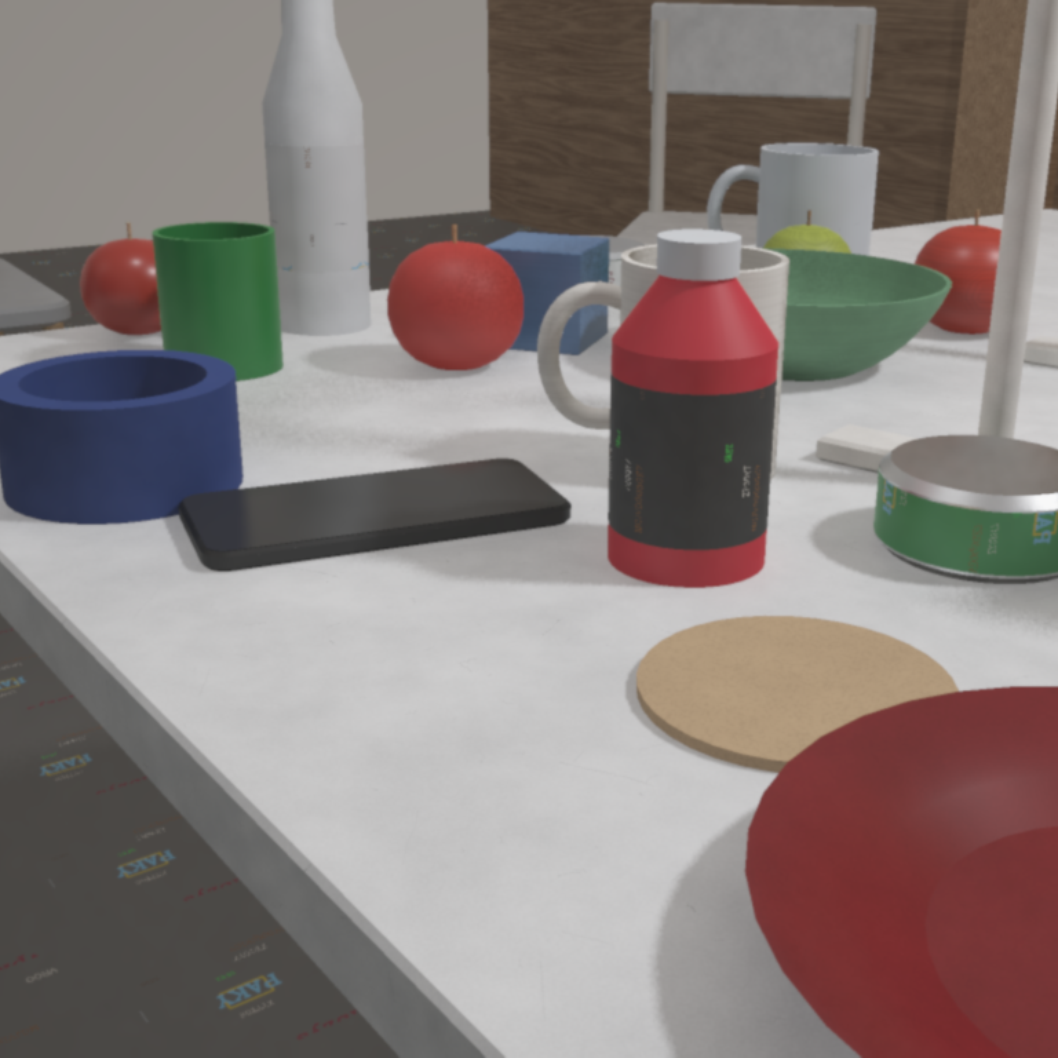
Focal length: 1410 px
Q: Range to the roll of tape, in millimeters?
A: Around 557 mm.
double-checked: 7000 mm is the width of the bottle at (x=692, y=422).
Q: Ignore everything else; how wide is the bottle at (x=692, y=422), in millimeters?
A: I think there's been a mix-up: it looks like 59 mm, not 7000 mm.
